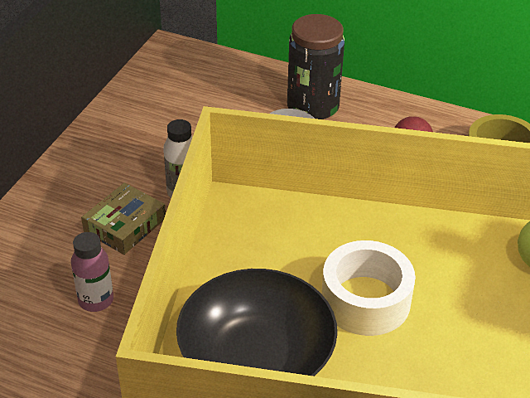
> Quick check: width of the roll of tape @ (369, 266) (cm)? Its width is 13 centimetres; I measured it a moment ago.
13
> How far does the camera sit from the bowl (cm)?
140.2
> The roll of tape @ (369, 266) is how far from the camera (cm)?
146.2
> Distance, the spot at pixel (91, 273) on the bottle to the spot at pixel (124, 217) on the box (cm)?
17.3
